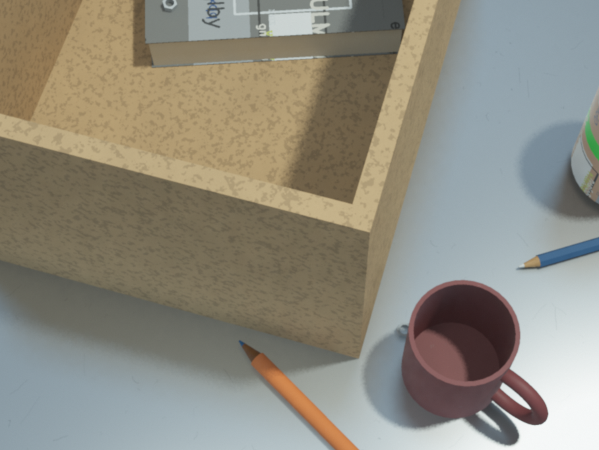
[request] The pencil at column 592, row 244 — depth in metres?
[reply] 0.824 metres.
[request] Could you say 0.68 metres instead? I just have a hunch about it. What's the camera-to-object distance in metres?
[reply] 0.824 metres.
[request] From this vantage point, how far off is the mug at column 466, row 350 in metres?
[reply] 0.8 metres.
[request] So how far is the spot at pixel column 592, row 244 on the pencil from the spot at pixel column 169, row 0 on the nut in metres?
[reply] 0.359 metres.
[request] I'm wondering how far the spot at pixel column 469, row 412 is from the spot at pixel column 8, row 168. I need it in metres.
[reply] 0.337 metres.
